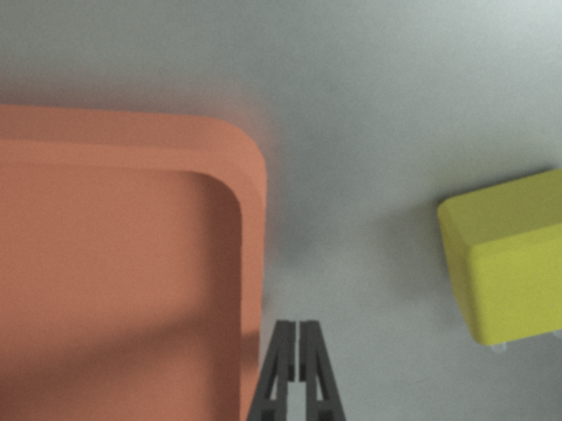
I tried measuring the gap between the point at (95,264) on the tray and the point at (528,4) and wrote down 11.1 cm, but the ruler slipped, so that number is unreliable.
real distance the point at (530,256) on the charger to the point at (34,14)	12.4 cm
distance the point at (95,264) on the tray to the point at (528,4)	12.9 cm
